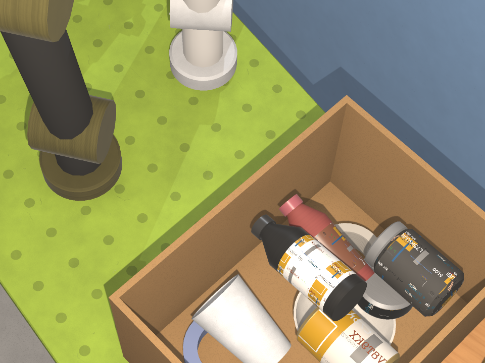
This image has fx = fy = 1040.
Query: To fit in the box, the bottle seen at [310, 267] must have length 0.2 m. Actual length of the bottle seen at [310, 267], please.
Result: Approximately 0.16 m.
